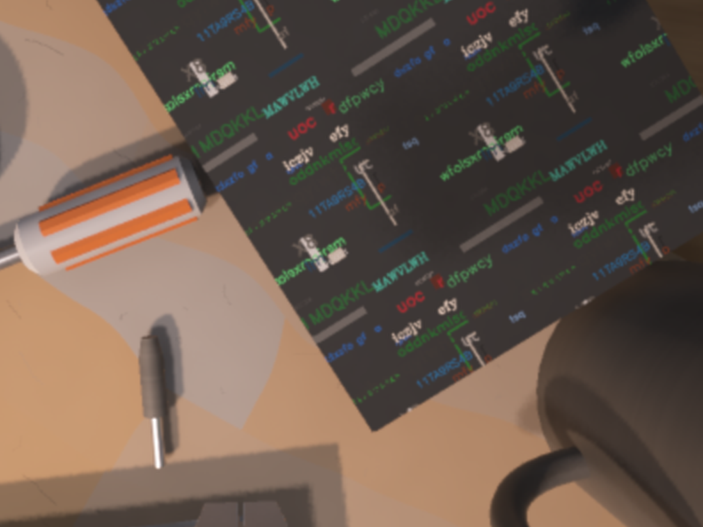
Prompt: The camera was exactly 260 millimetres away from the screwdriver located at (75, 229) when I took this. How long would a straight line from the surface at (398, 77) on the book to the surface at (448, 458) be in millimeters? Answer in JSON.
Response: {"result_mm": 166}

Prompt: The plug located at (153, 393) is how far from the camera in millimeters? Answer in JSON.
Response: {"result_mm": 286}

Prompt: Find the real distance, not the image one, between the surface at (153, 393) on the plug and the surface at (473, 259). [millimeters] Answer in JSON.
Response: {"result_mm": 140}

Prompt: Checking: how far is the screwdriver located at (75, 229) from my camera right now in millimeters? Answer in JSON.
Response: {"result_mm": 260}

